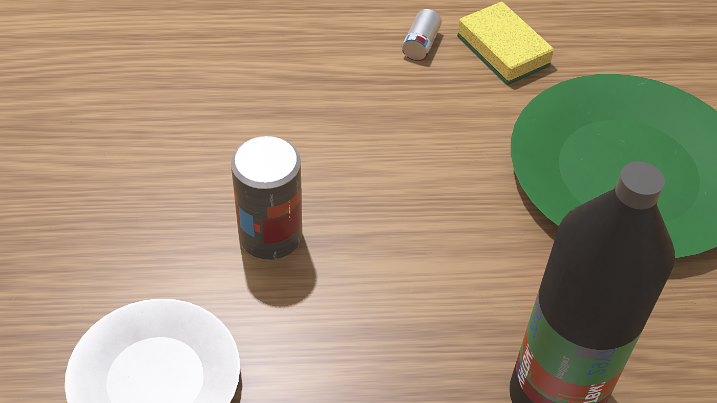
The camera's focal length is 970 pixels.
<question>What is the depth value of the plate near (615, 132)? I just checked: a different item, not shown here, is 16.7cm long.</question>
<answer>111.6cm</answer>
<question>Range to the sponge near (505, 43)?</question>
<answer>116.9cm</answer>
